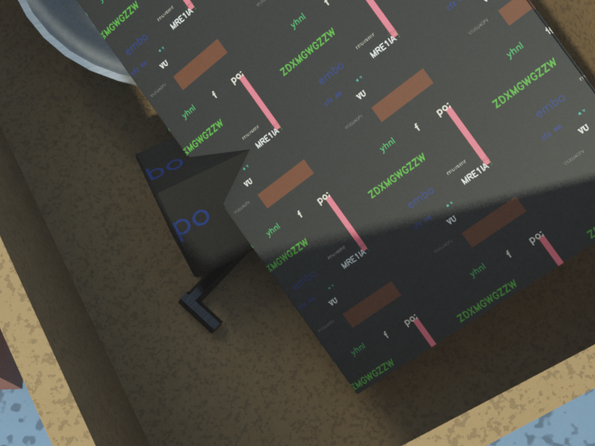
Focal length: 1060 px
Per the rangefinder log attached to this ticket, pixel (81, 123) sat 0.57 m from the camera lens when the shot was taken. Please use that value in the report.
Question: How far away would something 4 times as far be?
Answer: 2.28 m.

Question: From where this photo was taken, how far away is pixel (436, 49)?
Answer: 0.46 m.

